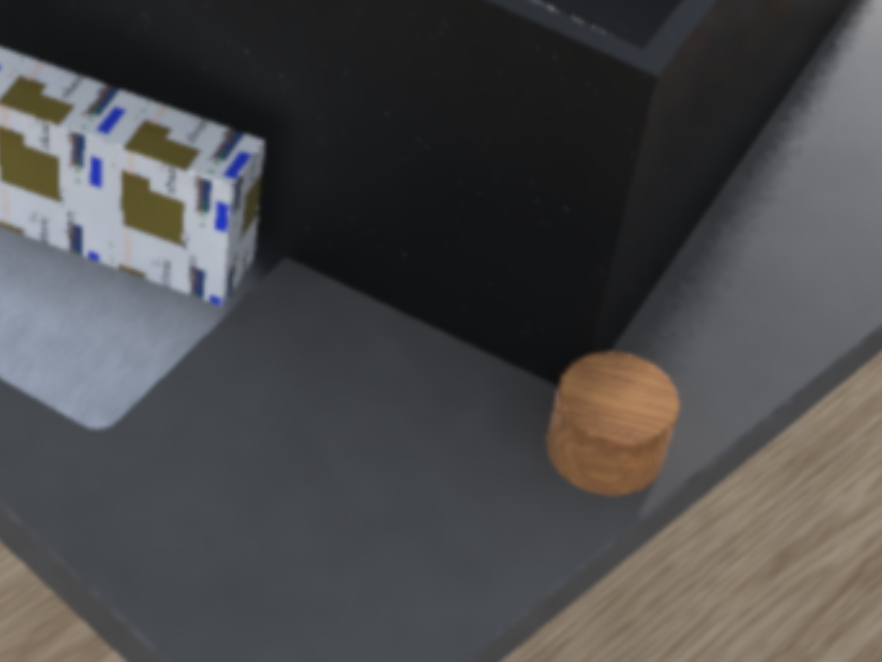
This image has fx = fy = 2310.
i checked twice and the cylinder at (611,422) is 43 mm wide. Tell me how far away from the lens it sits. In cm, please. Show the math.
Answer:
Actual span = 4.3 cm (as stated)
Edges: (553, 408), (669, 437)
Span in the image = √((669 − 553)² + (437 − 408)²) = 120 px
Distance from the camera = focal length × actual span / span in the image = 2310 × 4.3 / 120 = 82.8 cm
